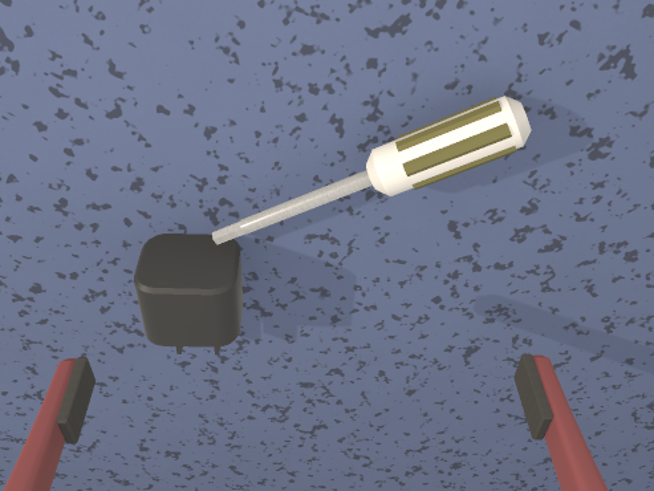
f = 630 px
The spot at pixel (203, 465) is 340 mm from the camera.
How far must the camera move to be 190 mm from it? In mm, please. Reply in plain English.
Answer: That comes to 150 mm.
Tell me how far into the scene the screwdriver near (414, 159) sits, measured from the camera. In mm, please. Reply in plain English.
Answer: 186 mm.
